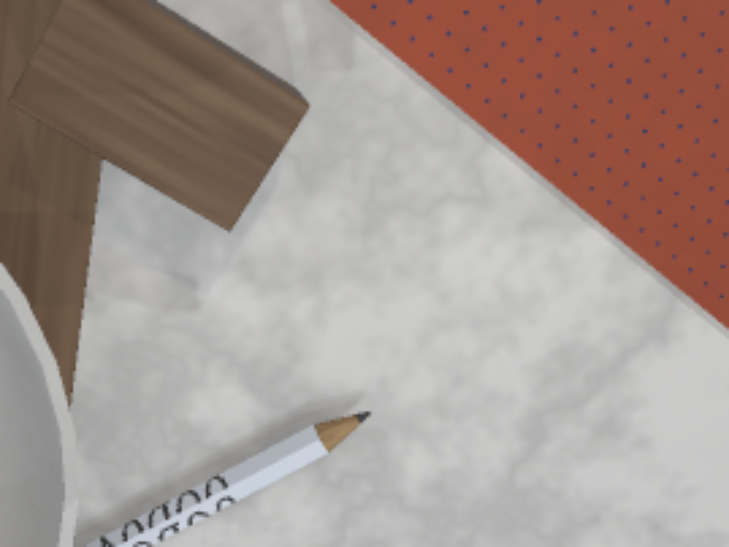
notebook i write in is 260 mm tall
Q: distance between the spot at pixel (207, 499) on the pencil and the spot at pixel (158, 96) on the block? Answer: Approximately 111 mm.
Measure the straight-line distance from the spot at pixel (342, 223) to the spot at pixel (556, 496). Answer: Approximately 101 mm.
